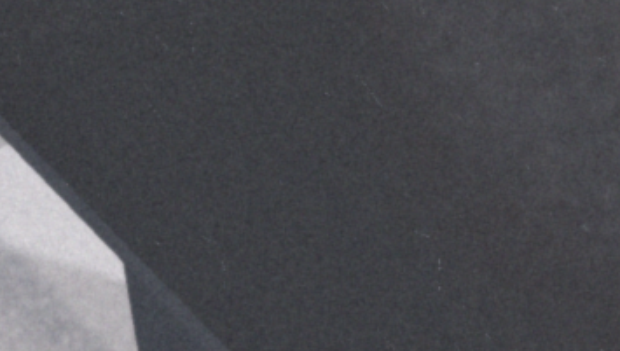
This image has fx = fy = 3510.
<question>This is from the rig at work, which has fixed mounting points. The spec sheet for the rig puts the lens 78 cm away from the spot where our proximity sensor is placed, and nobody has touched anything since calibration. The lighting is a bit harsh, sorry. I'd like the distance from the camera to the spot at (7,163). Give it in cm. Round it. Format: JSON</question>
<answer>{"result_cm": 92}</answer>
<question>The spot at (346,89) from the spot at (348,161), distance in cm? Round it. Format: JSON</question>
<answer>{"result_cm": 2}</answer>
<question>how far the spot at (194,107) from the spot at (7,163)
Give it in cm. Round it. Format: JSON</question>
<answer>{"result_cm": 21}</answer>
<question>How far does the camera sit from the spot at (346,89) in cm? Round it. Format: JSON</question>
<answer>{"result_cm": 64}</answer>
